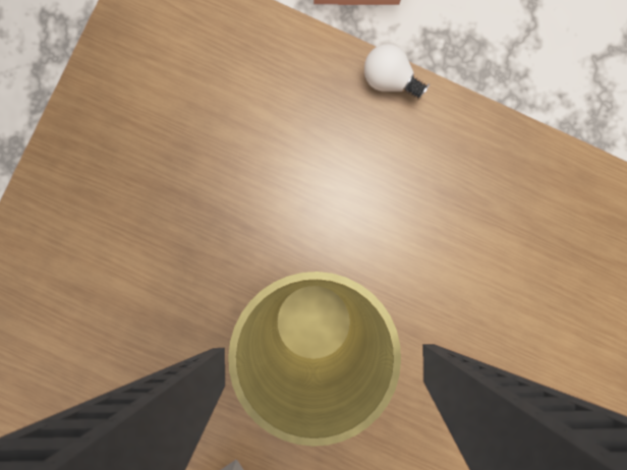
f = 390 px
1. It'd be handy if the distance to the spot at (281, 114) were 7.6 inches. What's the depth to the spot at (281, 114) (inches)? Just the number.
9.7
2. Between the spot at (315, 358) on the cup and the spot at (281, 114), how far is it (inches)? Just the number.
6
